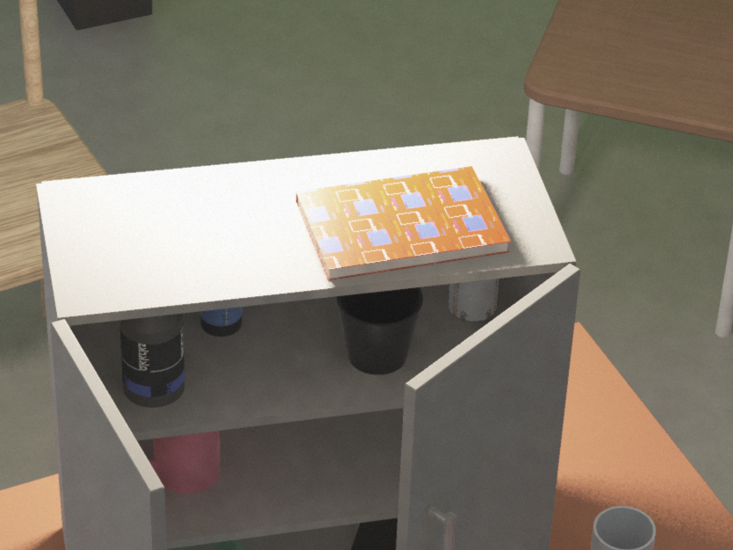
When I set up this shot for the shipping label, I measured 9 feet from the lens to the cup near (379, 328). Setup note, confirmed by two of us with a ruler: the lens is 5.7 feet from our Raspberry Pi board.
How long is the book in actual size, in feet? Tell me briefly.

The true length of the book, not its pixel size, is 0.7 feet.

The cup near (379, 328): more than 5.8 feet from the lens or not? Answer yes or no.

yes

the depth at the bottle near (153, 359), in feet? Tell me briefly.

Seen from the camera, the bottle near (153, 359) lies at a depth of 8.8 feet.

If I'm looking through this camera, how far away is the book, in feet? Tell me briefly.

Seen from the camera, the book lies at a depth of 8.9 feet.

